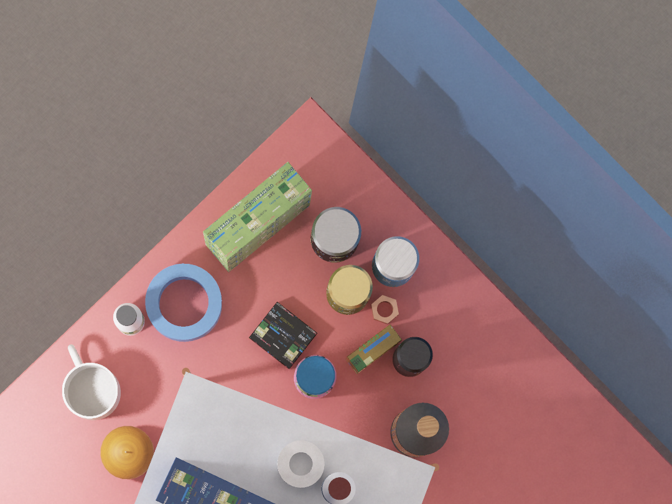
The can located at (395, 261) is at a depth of 3.69 m.
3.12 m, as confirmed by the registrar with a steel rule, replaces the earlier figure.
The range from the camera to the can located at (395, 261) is 3.12 m.
